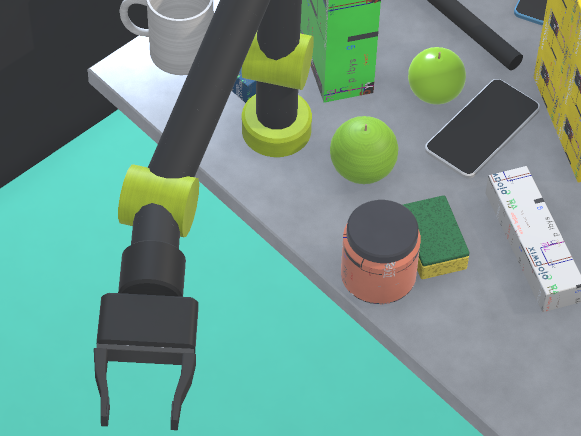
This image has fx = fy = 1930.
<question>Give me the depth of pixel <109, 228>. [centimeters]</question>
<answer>The camera is separated from pixel <109, 228> by 304cm.</answer>
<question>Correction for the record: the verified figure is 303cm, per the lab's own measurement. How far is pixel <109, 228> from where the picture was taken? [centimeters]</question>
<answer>The z-distance from the camera to pixel <109, 228> is 303cm.</answer>
